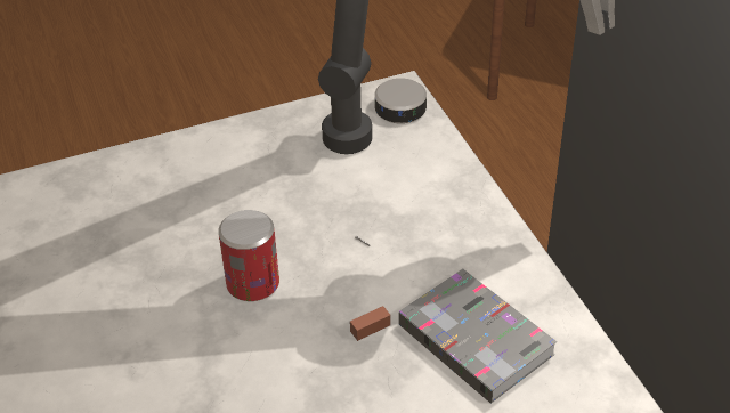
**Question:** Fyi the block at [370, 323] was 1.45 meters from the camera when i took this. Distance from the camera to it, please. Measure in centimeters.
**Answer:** Using the given value, 145 cm.

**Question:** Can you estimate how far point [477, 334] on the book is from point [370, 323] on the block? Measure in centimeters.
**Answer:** Straight line: 14 cm.

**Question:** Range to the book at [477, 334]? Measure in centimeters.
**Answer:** 143 cm from the camera.

